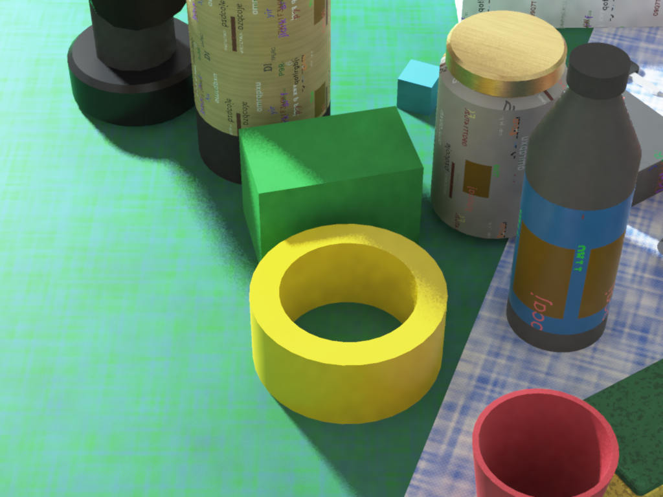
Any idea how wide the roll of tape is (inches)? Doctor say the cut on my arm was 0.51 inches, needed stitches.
4.1
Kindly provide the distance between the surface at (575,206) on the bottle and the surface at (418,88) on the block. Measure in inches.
9.7
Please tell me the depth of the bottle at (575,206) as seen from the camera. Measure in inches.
26.9
